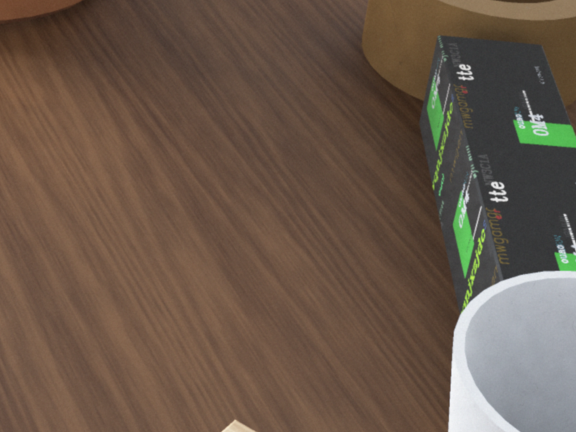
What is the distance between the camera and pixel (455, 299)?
51.5 centimeters
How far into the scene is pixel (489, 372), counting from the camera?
40.1 centimeters
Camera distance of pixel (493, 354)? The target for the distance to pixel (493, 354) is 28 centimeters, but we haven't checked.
39.9 centimeters
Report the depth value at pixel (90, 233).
52 centimeters
